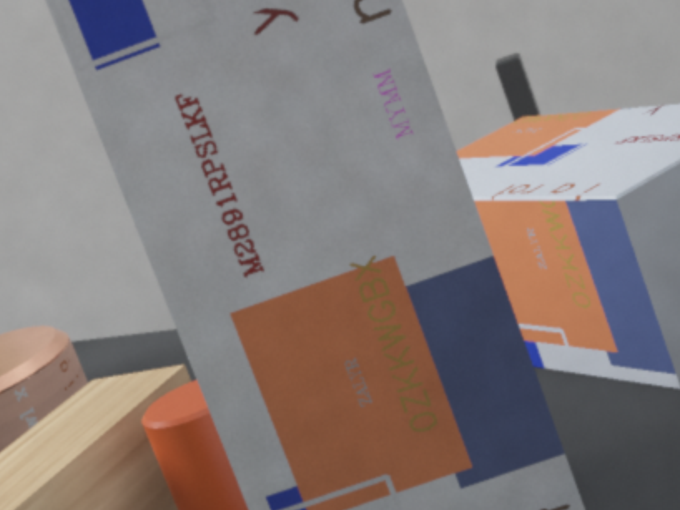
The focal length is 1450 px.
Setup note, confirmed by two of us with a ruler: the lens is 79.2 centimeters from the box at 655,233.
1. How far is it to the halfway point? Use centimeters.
39.6 centimeters
